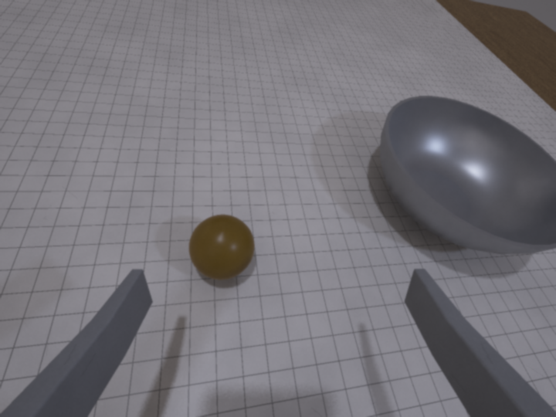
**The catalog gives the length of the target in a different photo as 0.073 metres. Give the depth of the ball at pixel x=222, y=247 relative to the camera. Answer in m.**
0.153 metres

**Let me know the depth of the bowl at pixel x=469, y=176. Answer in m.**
0.276 metres

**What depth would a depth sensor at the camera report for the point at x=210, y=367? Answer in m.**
0.152 metres

